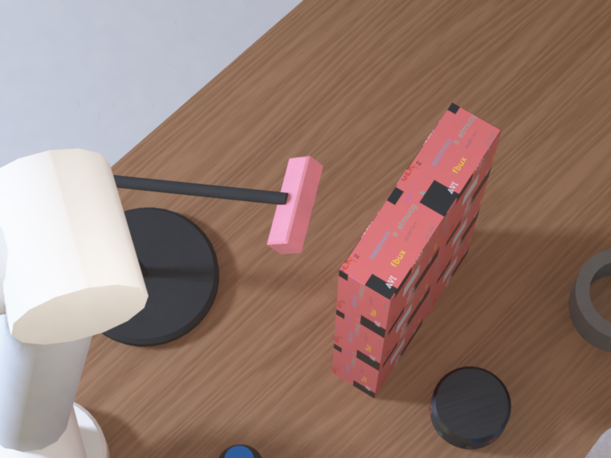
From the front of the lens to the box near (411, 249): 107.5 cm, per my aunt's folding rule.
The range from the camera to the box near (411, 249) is 107.5 cm.
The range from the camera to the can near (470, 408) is 125.9 cm.
